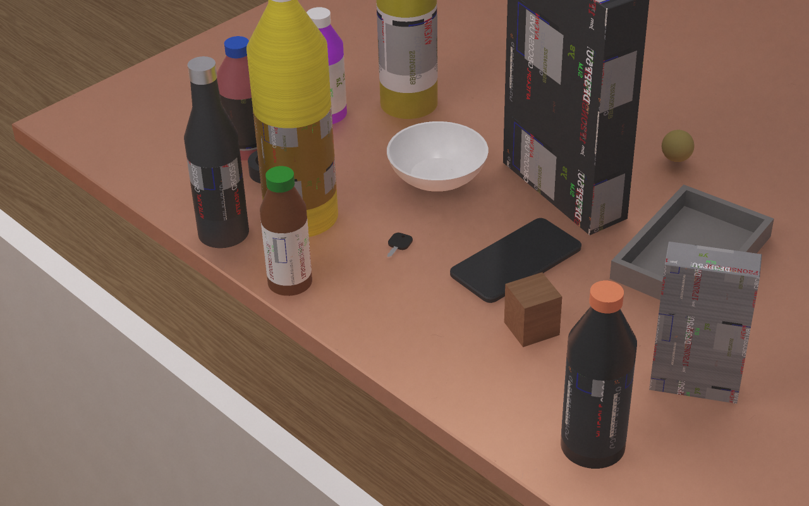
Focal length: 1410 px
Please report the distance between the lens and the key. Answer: About 1.64 metres.
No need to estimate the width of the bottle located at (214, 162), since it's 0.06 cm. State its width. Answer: Roughly 0.06 metres. The 0.06 cm figure must have the wrong number or unit.
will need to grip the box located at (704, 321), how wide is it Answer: Just about 0.09 metres.
